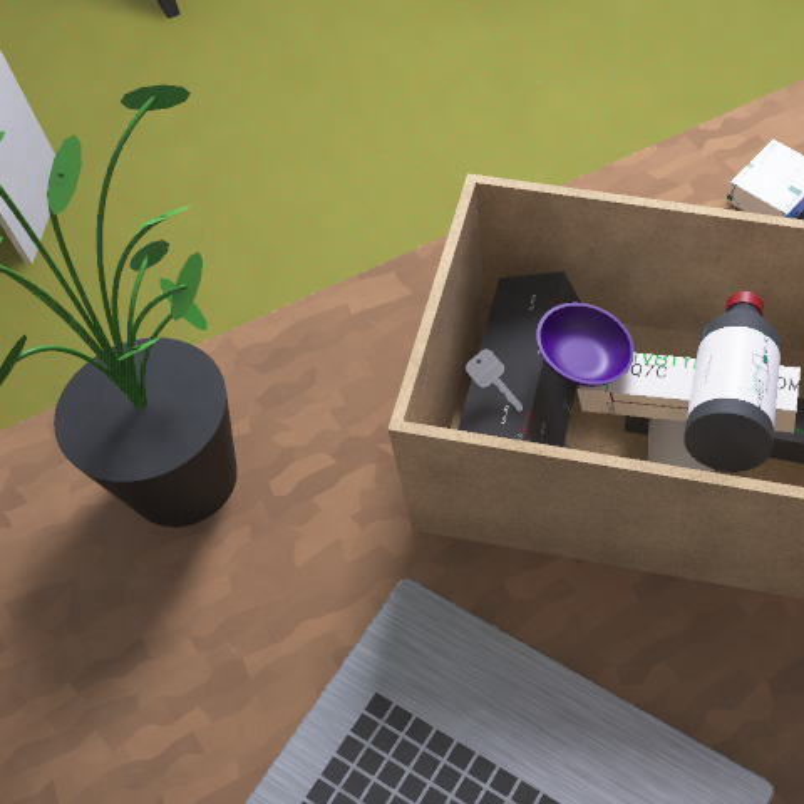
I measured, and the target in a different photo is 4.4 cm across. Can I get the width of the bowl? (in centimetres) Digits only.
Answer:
8.2
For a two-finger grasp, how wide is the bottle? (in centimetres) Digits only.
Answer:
6
